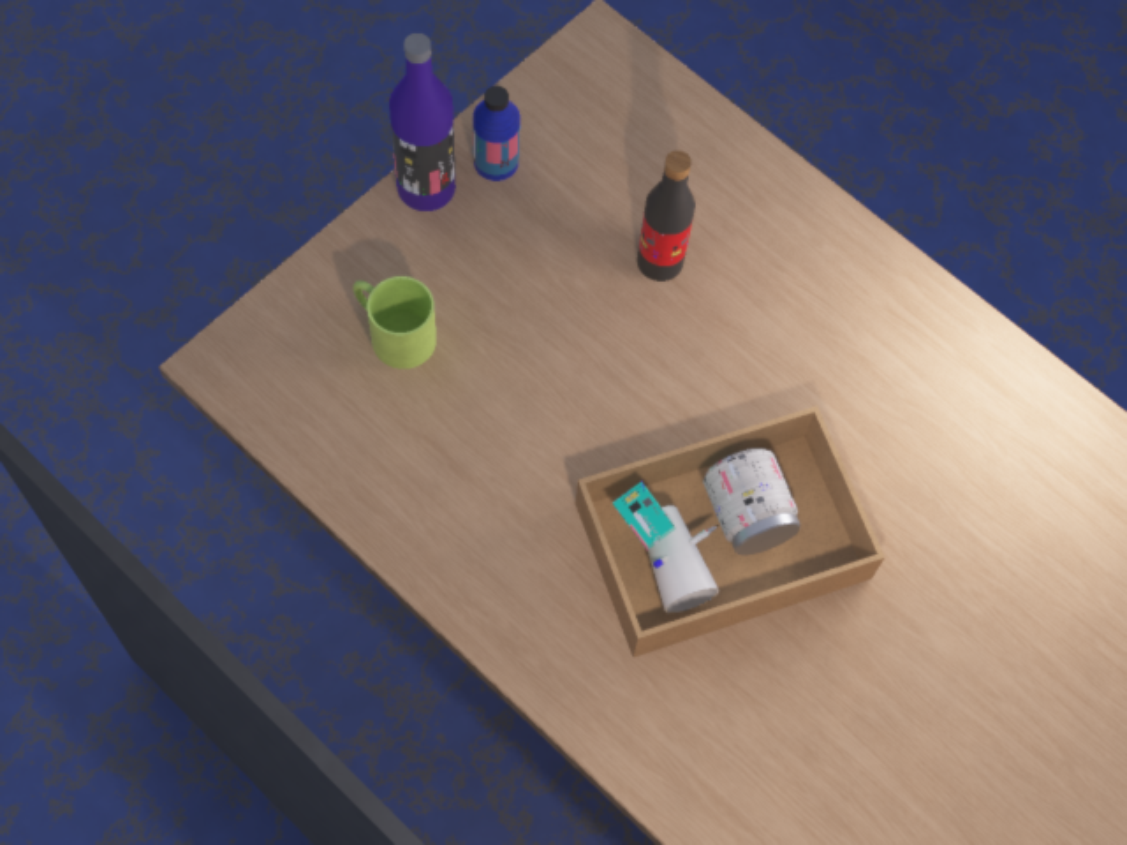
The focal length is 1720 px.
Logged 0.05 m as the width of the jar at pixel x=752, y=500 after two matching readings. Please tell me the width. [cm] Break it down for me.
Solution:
Actual span ≈ 5.0 cm (as stated)
There's nothing to calculate: the width is 5.0 cm.
